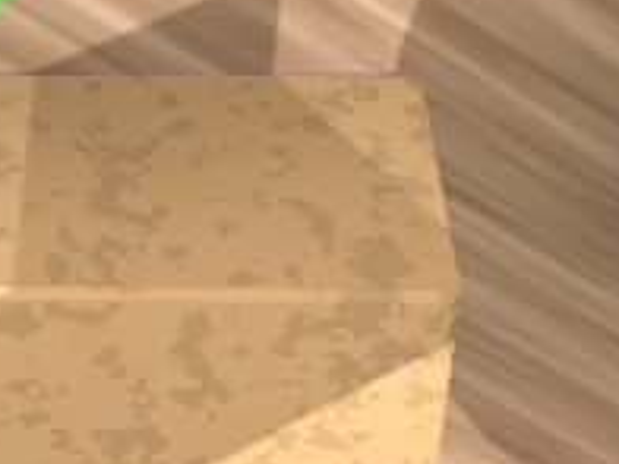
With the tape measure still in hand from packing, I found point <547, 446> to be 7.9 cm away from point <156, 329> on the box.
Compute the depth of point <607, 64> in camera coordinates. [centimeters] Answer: 16.7 cm
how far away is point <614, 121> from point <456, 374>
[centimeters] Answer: 4 cm
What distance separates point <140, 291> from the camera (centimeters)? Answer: 13.9 cm
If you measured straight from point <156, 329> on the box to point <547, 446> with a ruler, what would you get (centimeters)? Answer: 7.9 cm
